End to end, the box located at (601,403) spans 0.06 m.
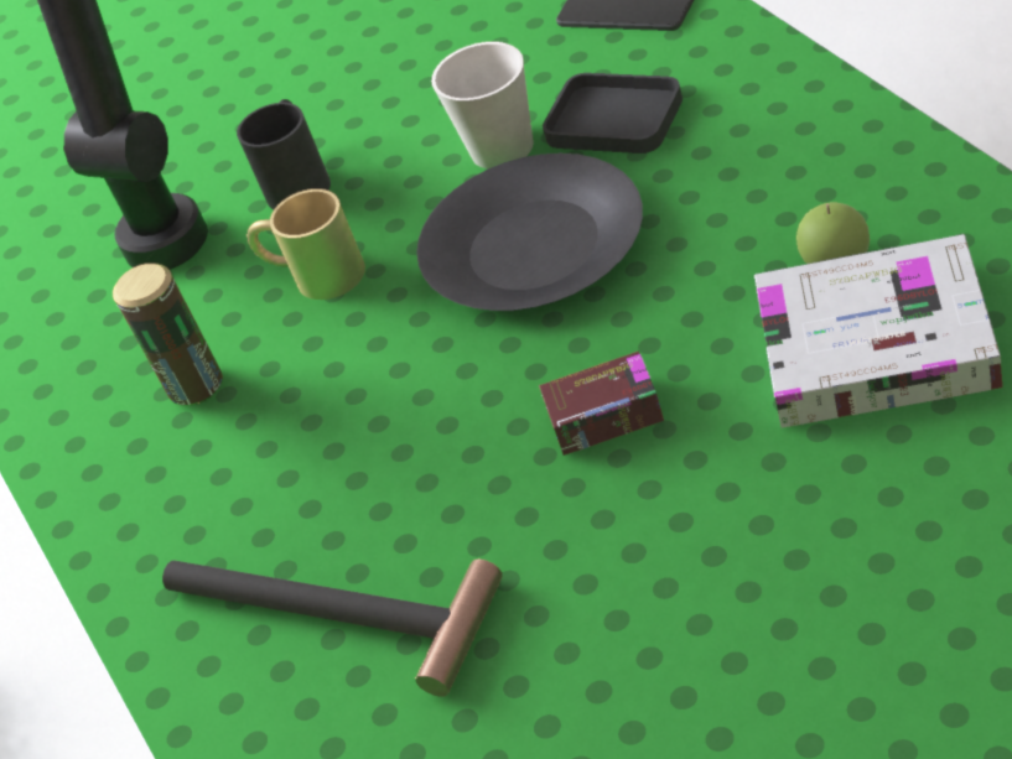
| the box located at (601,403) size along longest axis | 0.06 m |
